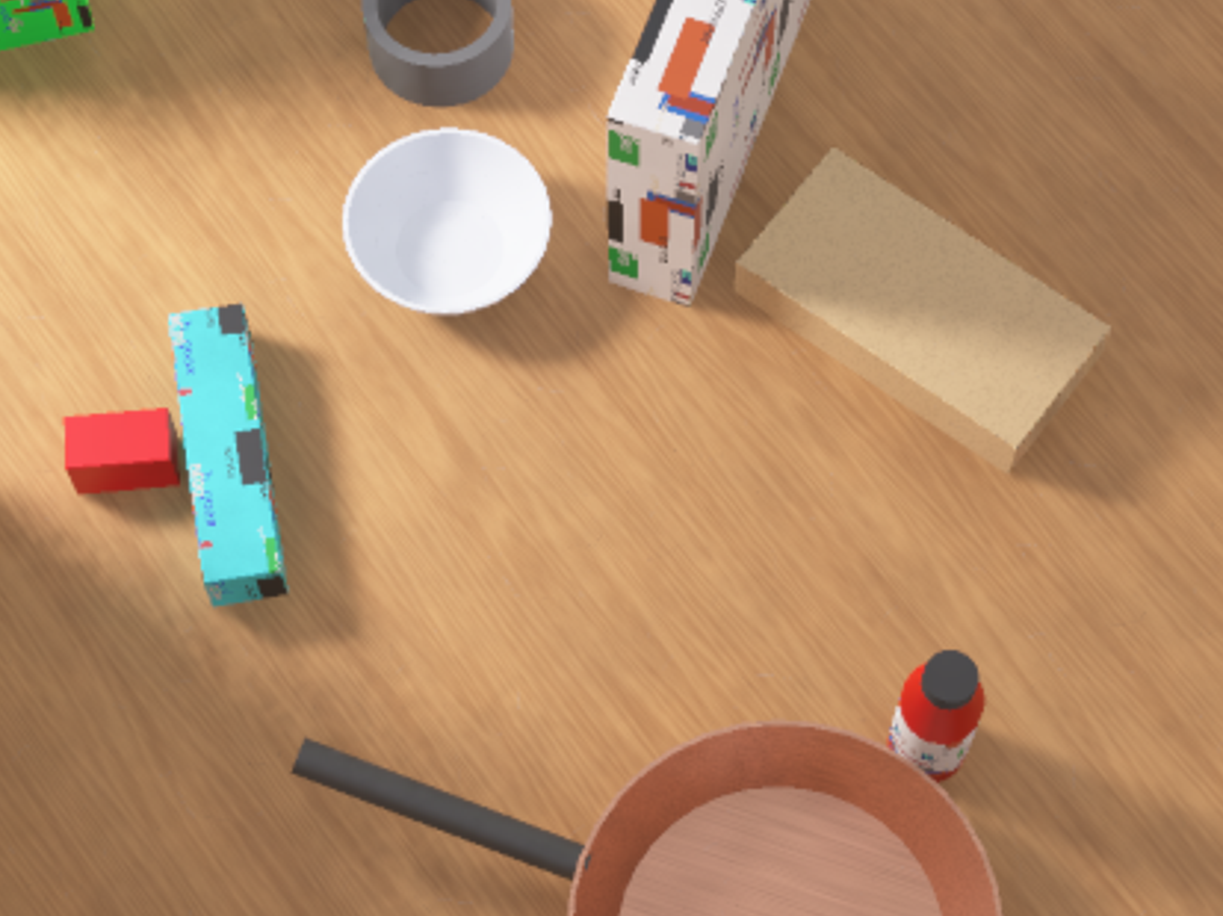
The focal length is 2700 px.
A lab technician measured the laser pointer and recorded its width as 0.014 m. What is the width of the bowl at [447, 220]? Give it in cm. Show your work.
Distance from the camera ≈ 165.4 cm
Opposite edges: (344, 223), (547, 223)
Size in the image = 547 − 344 = 203 px
Physical size = distance from the camera × size in the image / focal length = 165.4 × 203 / 2700 = 12.4 cm
